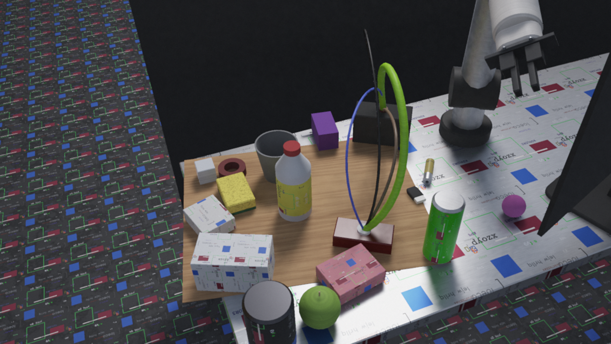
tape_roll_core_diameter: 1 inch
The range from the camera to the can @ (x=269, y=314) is 28.4 inches.
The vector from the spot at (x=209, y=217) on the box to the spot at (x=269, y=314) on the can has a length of 11.9 inches.
